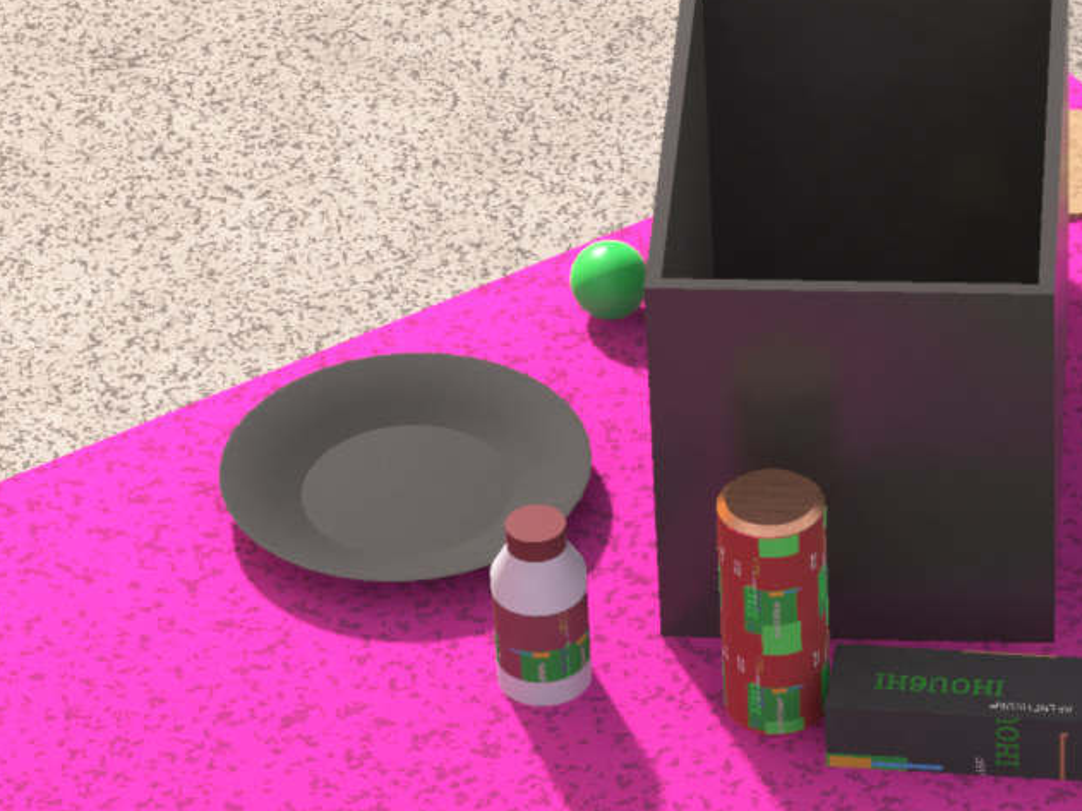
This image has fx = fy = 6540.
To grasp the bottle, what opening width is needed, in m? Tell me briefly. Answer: Maybe 0.05 metres.
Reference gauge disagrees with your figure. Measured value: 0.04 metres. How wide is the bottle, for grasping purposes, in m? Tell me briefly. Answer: Based on your figure, 0.04 metres.
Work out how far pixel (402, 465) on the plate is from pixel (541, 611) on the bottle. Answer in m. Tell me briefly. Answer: It comes to 0.19 metres.
